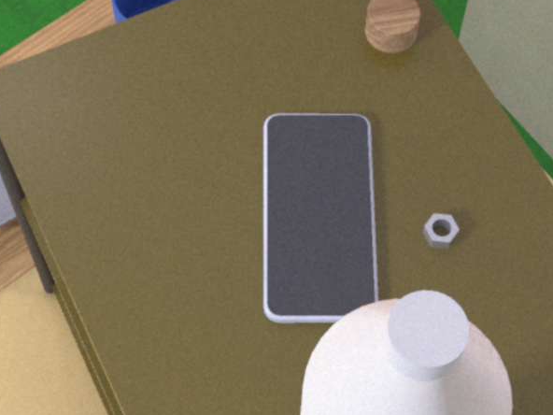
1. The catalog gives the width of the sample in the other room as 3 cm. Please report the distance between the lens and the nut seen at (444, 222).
84 cm
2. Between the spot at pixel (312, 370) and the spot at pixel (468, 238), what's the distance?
31.4 cm
